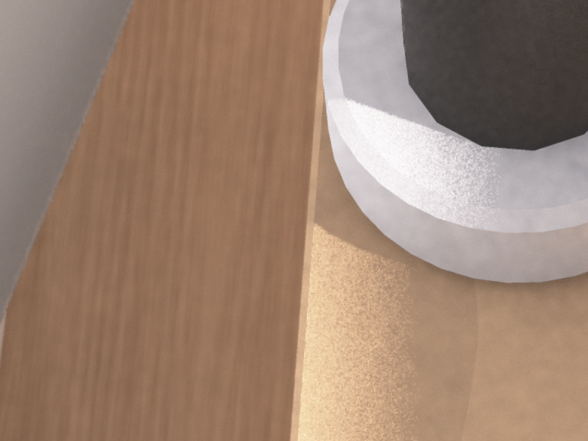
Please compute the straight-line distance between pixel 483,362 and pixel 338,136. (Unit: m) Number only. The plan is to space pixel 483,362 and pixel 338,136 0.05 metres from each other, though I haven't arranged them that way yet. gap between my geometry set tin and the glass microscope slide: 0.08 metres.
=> 0.06
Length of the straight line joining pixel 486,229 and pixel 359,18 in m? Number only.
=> 0.06
